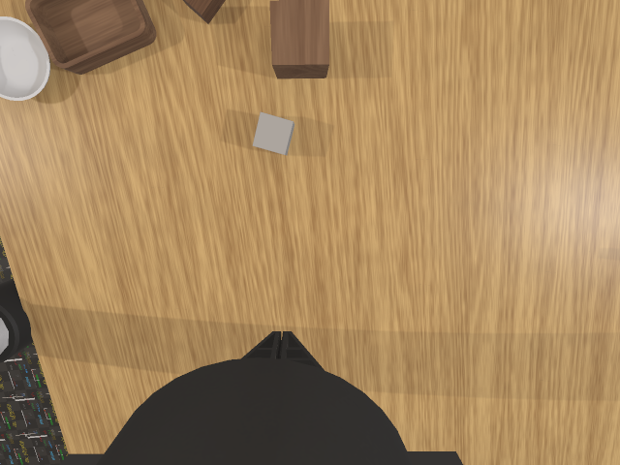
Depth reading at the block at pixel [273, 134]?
336mm.

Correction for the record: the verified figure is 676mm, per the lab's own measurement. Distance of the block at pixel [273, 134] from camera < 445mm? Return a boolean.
false

